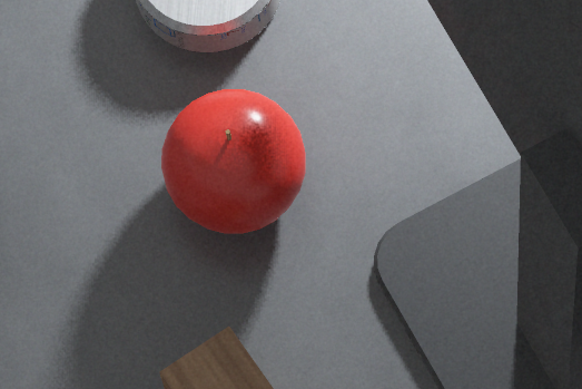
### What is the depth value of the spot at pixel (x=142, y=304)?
Around 6.6 ft.

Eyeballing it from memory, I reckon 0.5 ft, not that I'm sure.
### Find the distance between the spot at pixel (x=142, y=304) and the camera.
I'd estimate 6.6 ft.

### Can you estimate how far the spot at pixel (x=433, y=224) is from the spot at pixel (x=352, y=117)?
It's about 0.3 ft.

